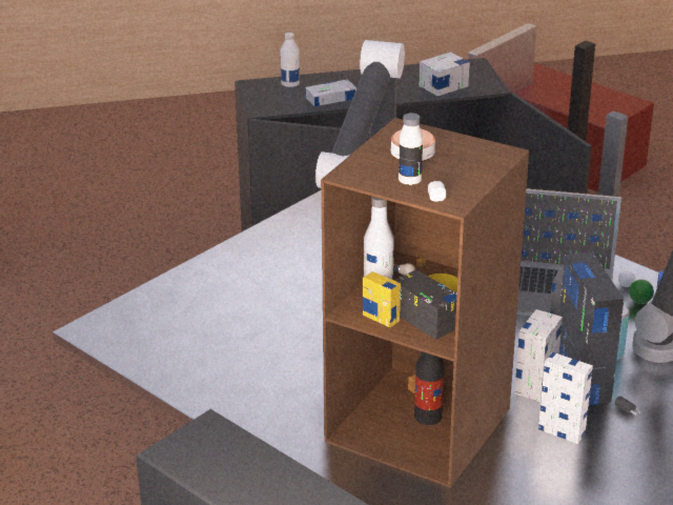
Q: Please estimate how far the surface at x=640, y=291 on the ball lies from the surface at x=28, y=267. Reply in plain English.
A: The direct distance between the surface at x=640, y=291 on the ball and the surface at x=28, y=267 works out to 2.69 m.
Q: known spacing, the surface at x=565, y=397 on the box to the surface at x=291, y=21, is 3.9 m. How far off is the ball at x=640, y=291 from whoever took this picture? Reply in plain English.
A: The depth at the ball at x=640, y=291 is 3.37 m.
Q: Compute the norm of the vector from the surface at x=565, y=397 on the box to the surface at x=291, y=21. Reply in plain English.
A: The vector from the surface at x=565, y=397 on the box to the surface at x=291, y=21 has a length of 3.9 m.
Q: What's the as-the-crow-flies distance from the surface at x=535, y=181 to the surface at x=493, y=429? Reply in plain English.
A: The Euclidean distance from the surface at x=535, y=181 to the surface at x=493, y=429 measures 1.71 m.
